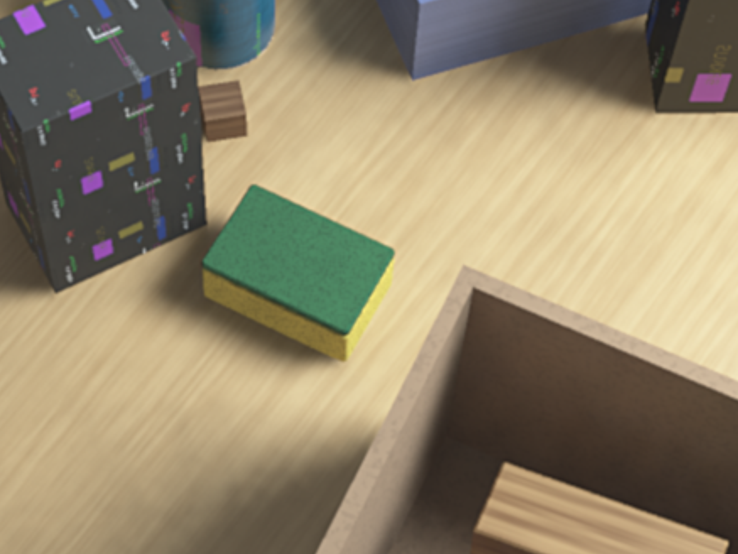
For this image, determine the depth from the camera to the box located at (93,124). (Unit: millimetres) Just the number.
963
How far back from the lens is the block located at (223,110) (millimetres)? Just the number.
1113
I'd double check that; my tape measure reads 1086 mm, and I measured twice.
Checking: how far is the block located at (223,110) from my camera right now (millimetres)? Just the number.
1086
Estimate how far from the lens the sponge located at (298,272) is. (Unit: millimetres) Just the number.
1024
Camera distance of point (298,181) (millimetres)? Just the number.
1093
